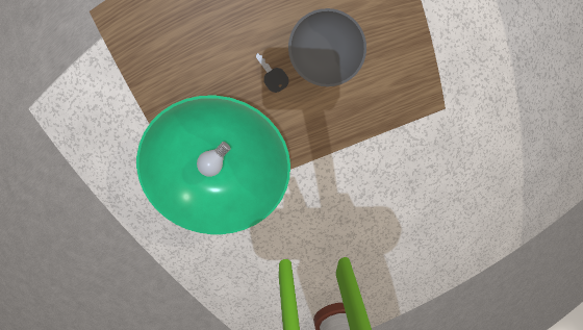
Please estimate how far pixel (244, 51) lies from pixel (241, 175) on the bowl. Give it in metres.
0.158
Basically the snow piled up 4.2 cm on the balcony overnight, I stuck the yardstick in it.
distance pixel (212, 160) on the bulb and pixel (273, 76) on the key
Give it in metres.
0.122
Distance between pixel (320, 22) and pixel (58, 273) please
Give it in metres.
1.992
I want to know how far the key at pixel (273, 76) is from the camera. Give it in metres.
0.358
